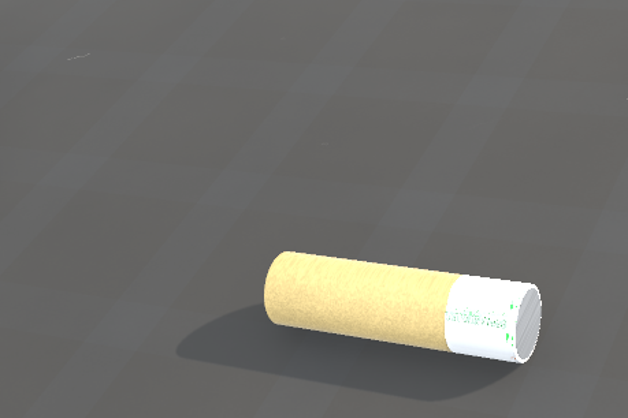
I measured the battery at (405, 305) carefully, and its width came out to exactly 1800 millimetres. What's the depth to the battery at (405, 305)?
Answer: 293 millimetres from the camera.
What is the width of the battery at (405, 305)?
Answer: 1800 millimetres can't be right. It looks like about 17 millimetres.
